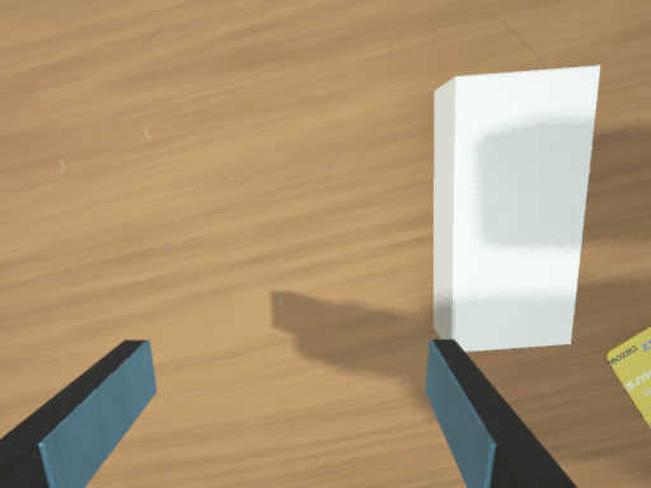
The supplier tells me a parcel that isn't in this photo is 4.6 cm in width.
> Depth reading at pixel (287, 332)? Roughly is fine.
~14 cm
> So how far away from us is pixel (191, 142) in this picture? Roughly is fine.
~13 cm
